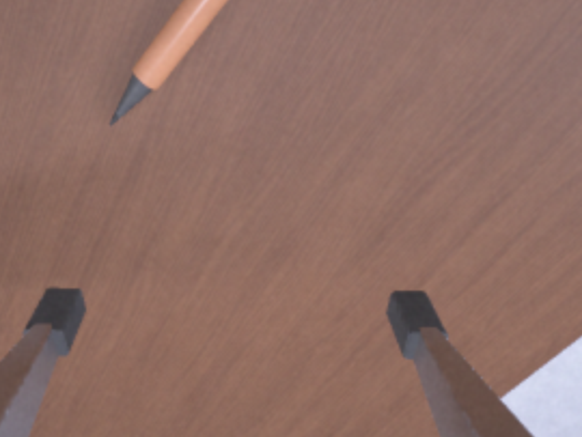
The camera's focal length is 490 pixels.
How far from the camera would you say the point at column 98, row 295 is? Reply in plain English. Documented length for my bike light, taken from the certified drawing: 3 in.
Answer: Looks like 14.7 in.
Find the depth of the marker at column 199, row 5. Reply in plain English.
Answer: 10.4 in.
